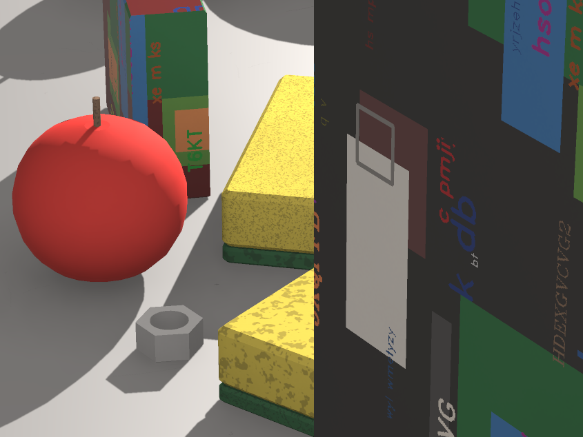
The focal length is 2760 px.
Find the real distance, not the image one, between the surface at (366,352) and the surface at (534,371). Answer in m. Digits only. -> 0.07
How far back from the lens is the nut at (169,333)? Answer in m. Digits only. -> 0.896
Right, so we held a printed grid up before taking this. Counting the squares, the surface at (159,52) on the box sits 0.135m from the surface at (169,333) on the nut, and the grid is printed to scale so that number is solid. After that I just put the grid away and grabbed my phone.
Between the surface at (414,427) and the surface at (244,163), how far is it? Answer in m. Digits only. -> 0.333
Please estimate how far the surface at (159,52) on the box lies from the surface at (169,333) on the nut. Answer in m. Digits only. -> 0.135
